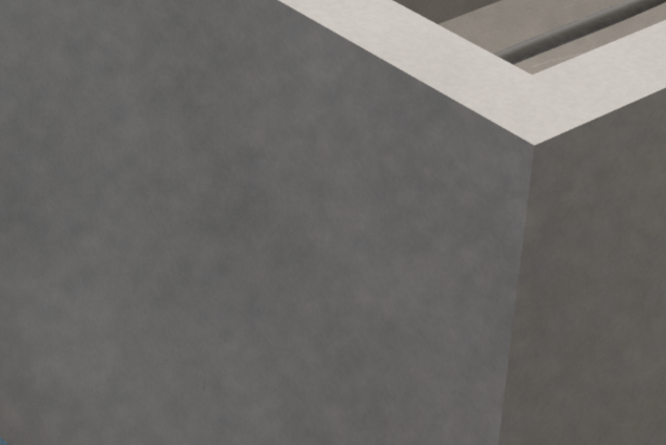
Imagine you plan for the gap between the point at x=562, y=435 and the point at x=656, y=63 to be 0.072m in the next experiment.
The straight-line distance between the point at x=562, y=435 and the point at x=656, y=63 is 0.05m.
